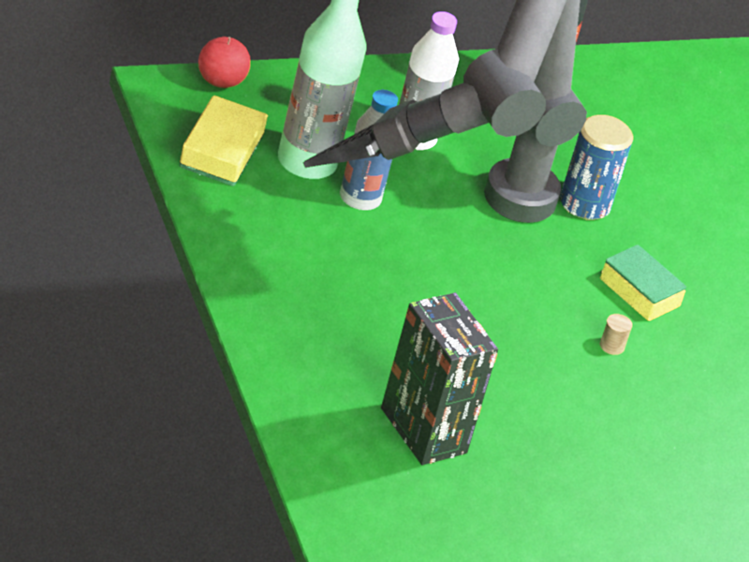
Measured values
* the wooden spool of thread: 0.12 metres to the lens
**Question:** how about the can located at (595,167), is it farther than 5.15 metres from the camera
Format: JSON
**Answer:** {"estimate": false}

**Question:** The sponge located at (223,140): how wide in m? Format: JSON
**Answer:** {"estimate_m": 0.08}

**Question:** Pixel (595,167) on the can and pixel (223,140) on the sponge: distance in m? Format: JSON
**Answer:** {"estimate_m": 0.46}

